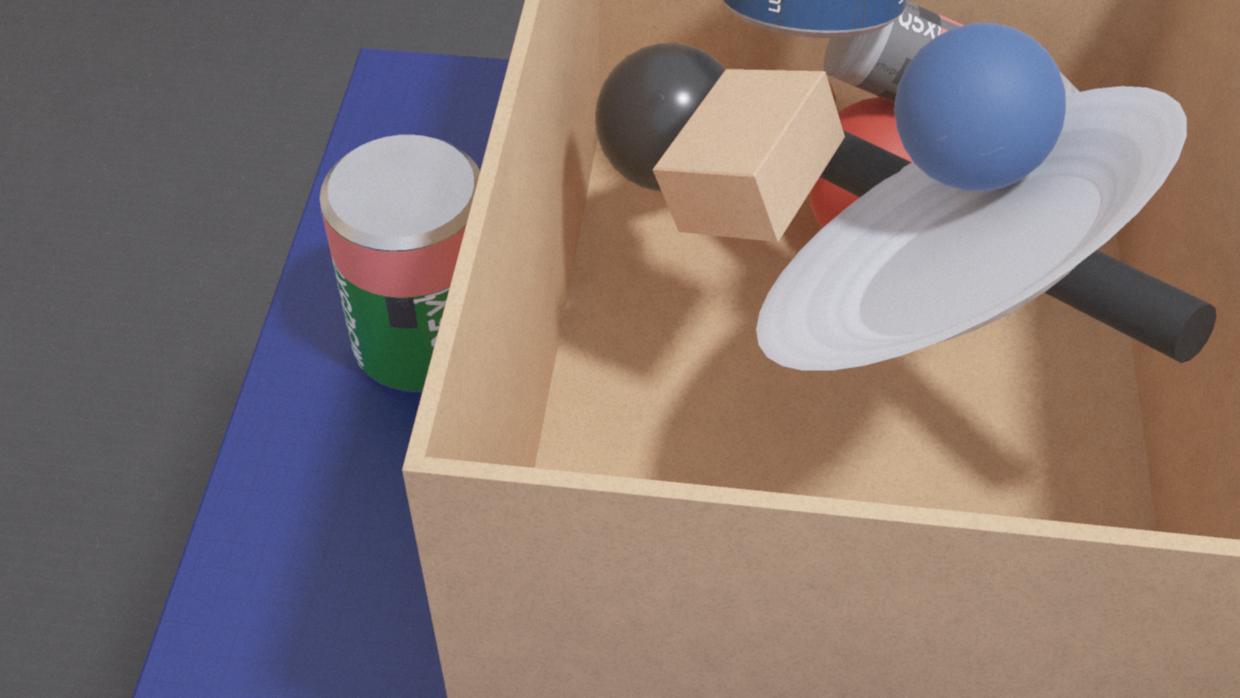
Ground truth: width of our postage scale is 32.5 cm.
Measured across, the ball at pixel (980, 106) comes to 6.5 cm.
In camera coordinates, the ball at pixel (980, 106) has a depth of 54.7 cm.
